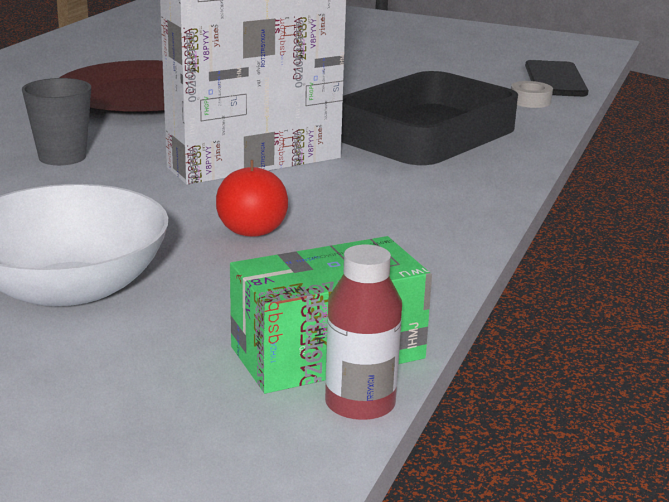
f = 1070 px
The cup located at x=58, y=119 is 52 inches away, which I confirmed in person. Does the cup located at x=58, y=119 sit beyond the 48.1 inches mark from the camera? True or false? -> true
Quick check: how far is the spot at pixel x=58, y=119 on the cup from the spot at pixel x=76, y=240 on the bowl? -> roughly 10.3 inches
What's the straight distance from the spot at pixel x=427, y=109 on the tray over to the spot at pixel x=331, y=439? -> roughly 33.4 inches
